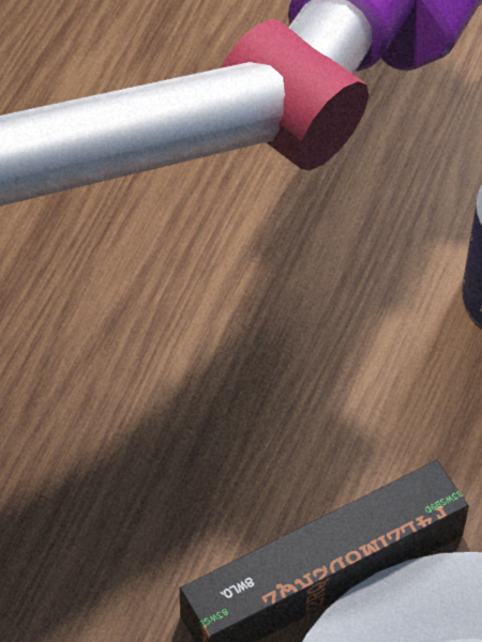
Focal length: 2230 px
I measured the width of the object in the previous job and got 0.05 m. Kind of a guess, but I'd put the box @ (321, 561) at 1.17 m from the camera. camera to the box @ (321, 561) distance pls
approx. 1.37 m
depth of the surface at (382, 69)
approx. 1.64 m
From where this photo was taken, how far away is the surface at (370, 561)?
approx. 1.38 m
